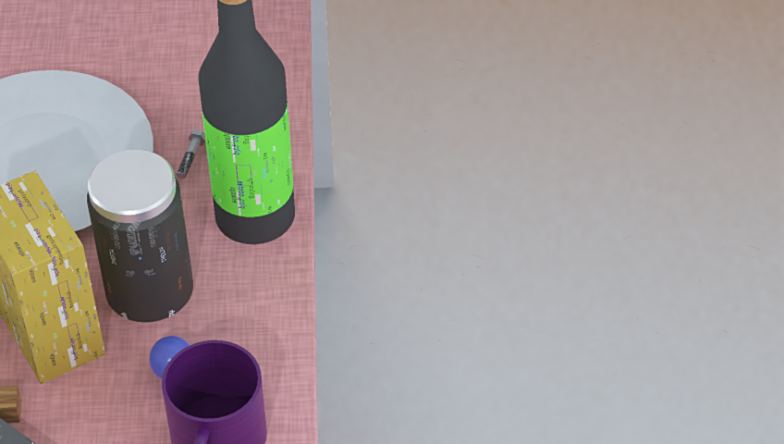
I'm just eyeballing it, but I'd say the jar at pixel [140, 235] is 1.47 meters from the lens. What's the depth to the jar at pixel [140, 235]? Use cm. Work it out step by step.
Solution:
Actual size: about 7.9 cm
Edges: (95, 244), (185, 226)
Size in pixels = sqrt((185 - 95)^2 + (244 - 226)^2) = 92 px
Focal length: about 1880 px
Depth = focal length * actual size / size in pixels = 1880 * 7.9 / 92 = 161.4 cm
